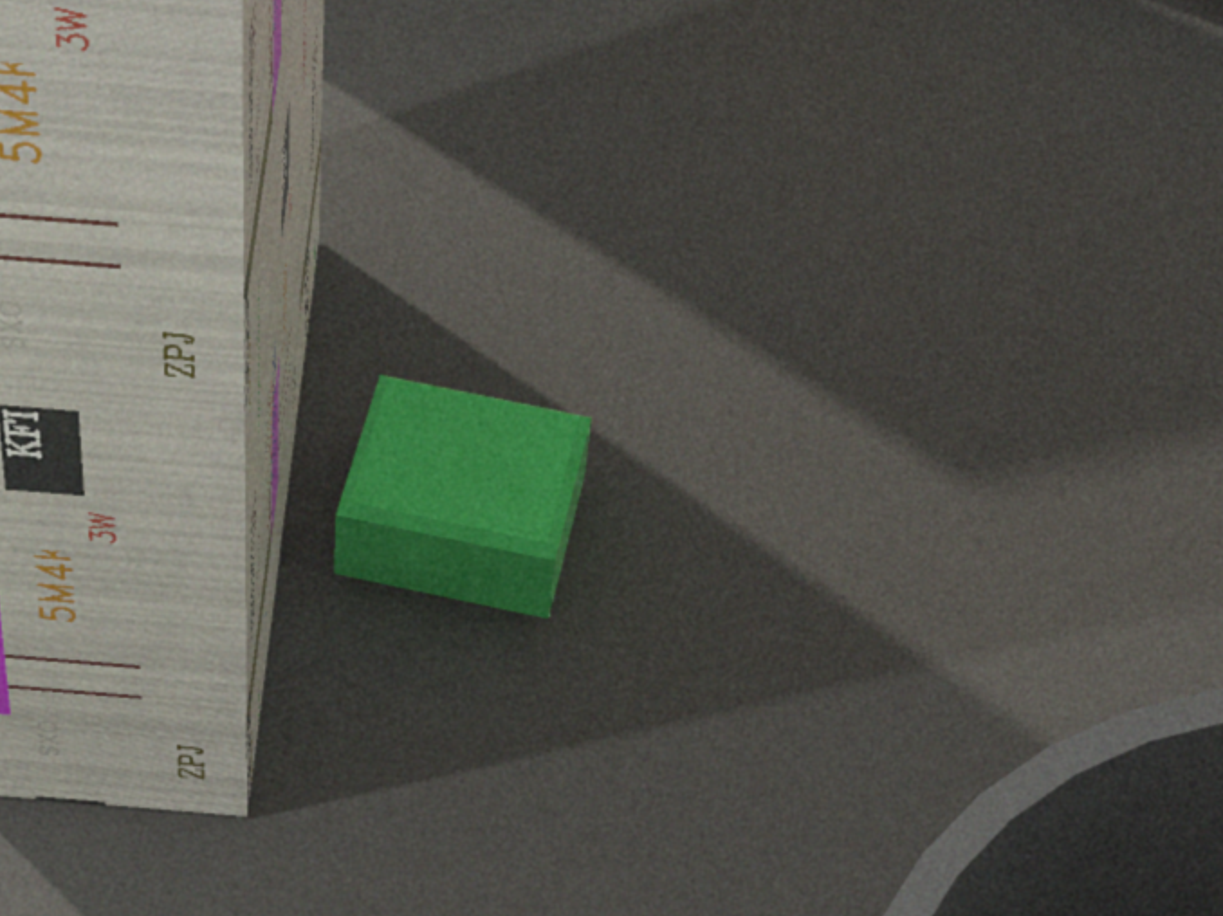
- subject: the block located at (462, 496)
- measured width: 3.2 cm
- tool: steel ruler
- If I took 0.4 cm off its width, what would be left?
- 2.8 cm
